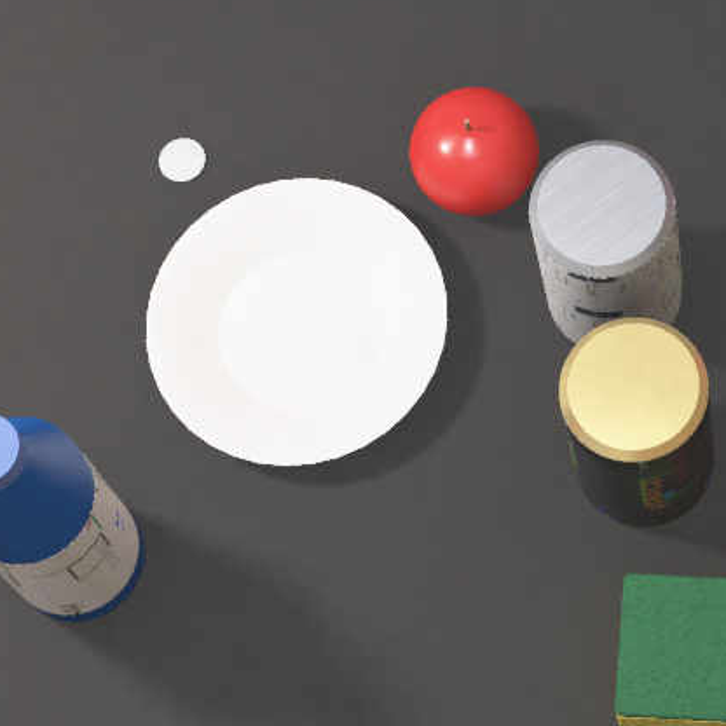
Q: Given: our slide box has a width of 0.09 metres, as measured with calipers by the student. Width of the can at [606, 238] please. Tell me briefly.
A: Just about 0.06 metres.
